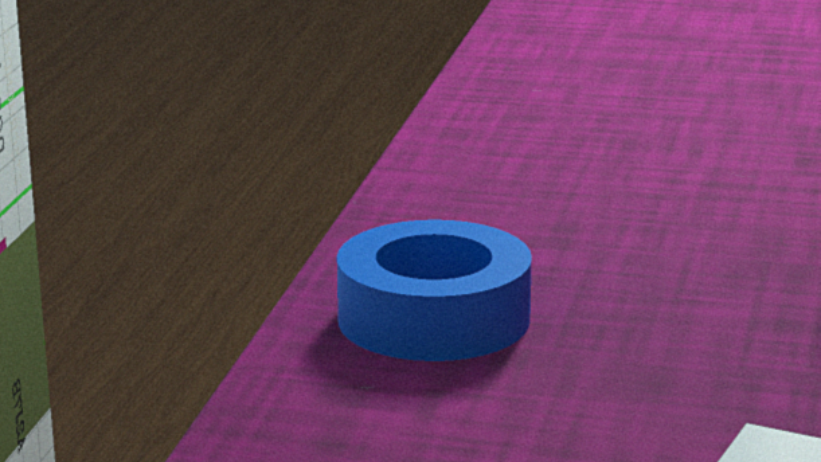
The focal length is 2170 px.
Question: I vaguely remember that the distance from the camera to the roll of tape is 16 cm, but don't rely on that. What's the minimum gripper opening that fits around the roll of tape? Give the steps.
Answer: Distance: about 58.6 cm
Edge pixels: (337, 290), (530, 290)
Apparent size = 530 - 337 = 193 px
Actual size = distance * apparent size / focal length = 58.6 * 193 / 2170 = 5.2 cm
